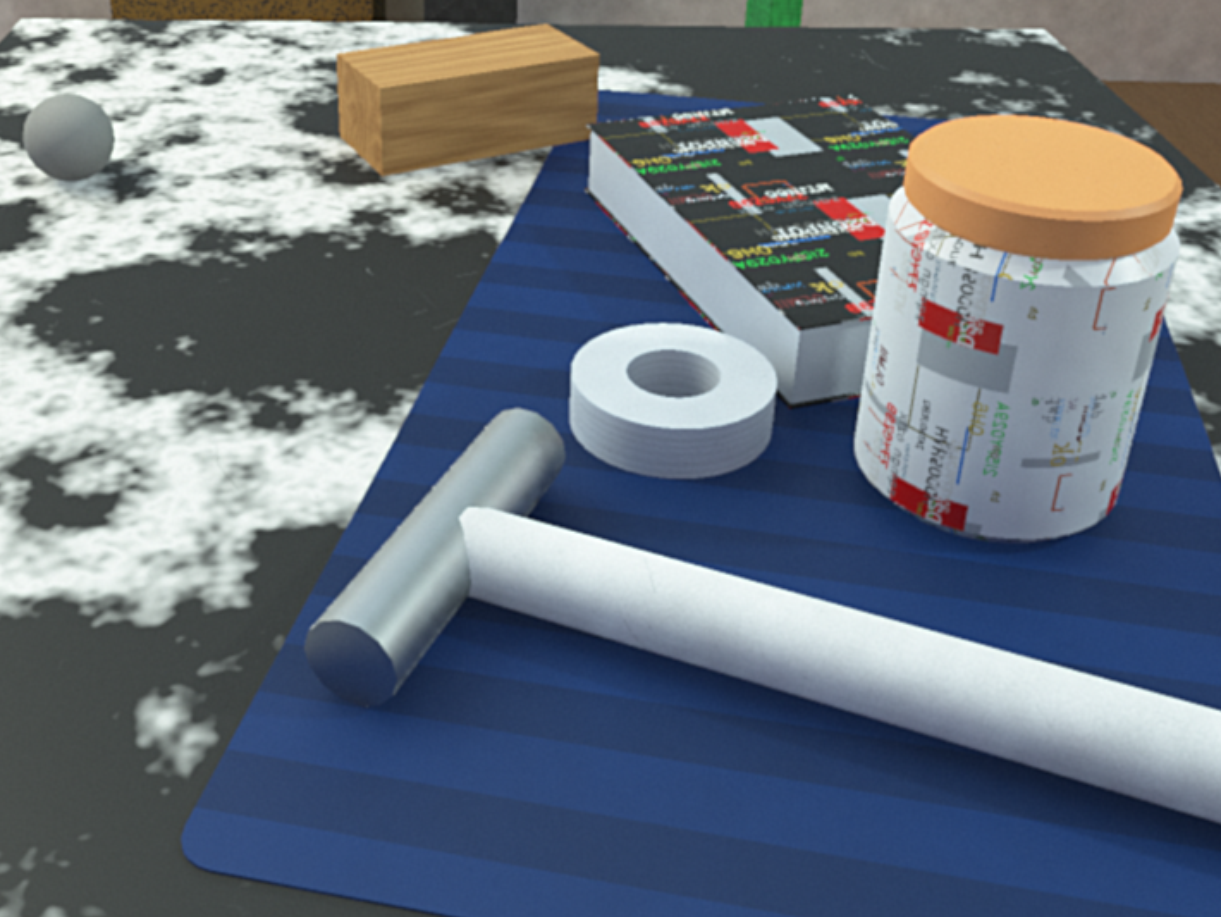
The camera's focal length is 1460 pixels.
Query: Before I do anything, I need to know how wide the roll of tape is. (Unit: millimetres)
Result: The roll of tape: about 65 mm.
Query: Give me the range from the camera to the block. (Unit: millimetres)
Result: Around 683 mm.
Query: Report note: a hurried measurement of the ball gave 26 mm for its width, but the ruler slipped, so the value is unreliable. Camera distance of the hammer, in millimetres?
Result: Looks like 366 mm.
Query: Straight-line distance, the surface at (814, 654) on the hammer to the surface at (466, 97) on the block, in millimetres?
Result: 382 mm
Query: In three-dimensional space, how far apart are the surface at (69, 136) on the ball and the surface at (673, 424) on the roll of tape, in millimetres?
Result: Roughly 330 mm.
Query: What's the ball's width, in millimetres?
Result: roughly 39 mm
